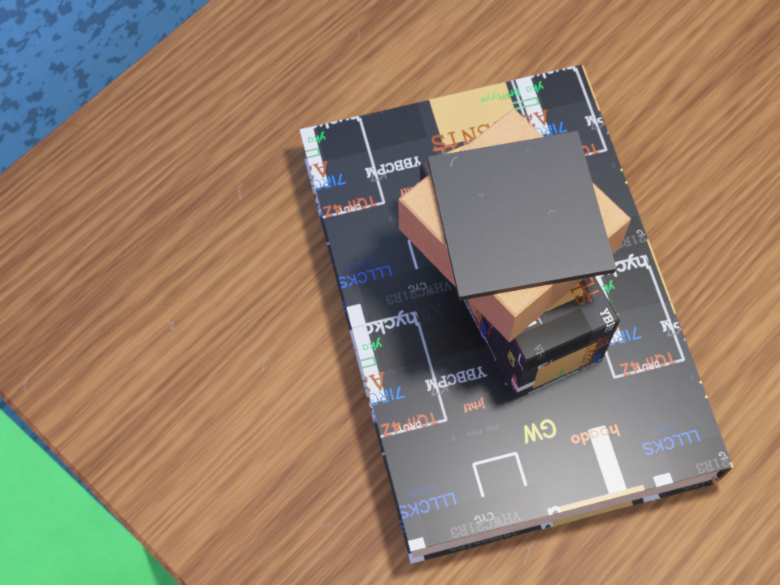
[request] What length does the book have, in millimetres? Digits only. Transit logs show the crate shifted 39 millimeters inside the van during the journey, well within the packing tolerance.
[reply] 196
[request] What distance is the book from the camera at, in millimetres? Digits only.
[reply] 508
